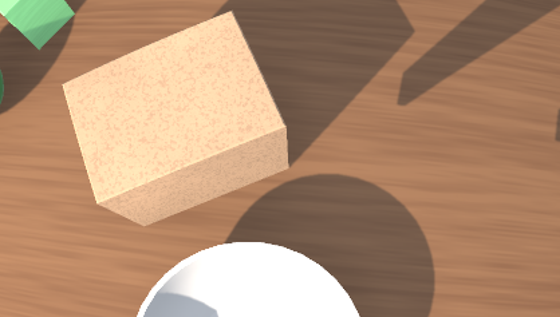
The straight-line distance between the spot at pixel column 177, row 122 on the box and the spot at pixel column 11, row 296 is 0.17 metres.
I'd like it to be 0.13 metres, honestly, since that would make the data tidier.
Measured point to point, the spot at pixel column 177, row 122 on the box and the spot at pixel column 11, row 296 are 0.17 metres apart.
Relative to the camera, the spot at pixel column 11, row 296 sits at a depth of 0.28 metres.
